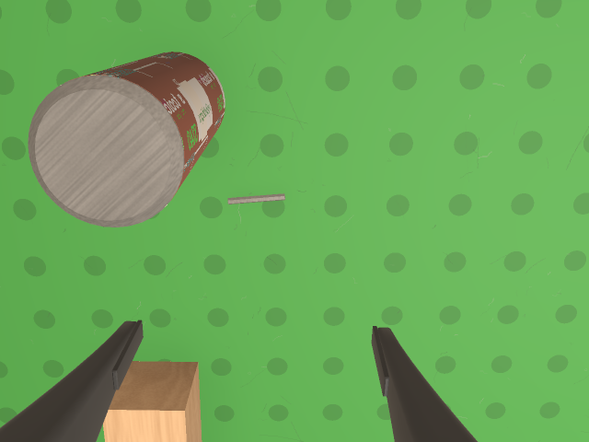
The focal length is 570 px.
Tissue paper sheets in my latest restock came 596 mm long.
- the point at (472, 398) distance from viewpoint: 385 mm.
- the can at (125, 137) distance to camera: 189 mm.
